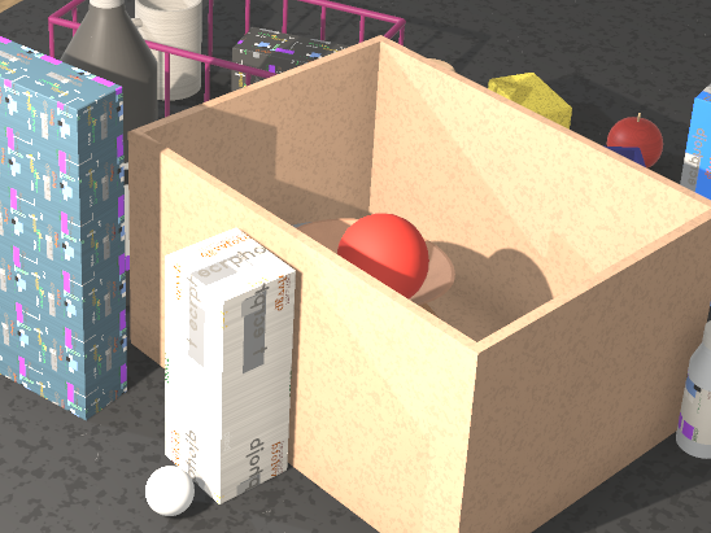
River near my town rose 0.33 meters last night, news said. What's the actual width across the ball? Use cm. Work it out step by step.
Depth ≈ 131.0 cm
Endpoints: (145, 490), (193, 490)
Apparent span = 193 - 145 = 48 px
Focal length ≈ 1680 px
Physical span = depth · apparent span / focal length = 131.0 · 48 / 1680 = 3.7 cm
